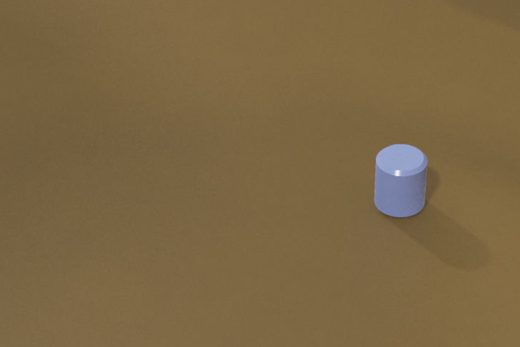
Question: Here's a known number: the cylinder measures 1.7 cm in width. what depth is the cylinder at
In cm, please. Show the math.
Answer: True size = 1.7 cm (given)
Endpoints: (375, 179), (425, 182)
Size in the image = √((425 − 375)² + (182 − 179)²) = 50 px
Focal length ≈ 1720 px
Distance from the camera = focal length × true size ÷ size in the image = 1720 × 1.7 ÷ 50 = 58.5 cm
